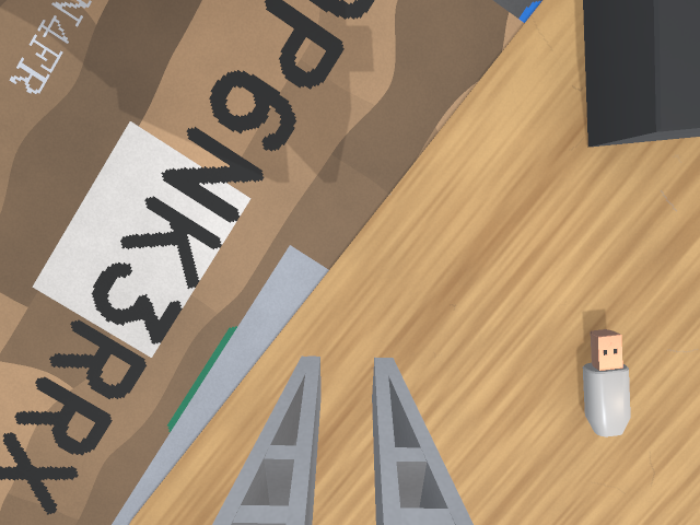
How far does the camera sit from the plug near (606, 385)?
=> 16.3 centimeters
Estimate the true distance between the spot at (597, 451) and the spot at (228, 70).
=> 18.5 centimeters
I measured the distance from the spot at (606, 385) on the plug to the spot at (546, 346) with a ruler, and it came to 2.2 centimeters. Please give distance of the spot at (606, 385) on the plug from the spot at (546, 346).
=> 2.2 centimeters
